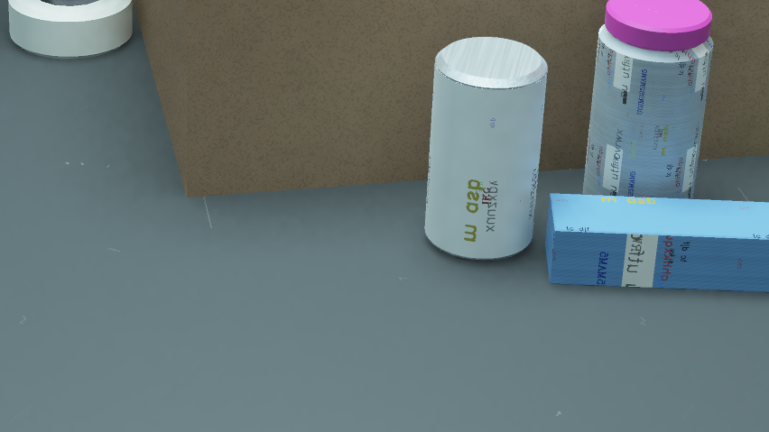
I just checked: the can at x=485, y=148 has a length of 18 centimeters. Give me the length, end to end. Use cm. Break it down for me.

Actual size = 18.0 cm (as stated)
No estimate is needed, so the answer is 18.0 cm.
